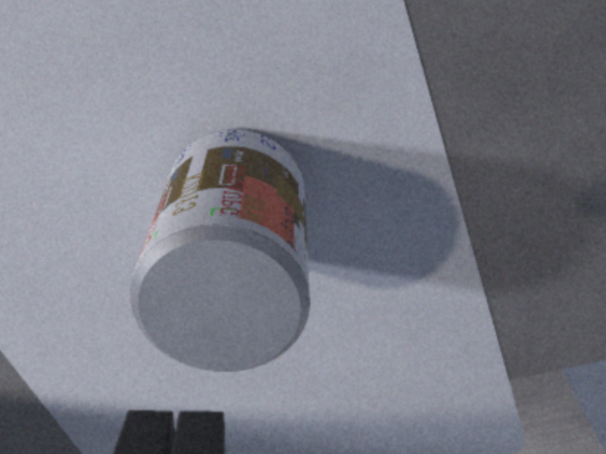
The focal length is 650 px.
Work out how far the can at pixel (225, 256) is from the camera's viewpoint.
10 in
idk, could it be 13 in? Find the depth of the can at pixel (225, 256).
10 in
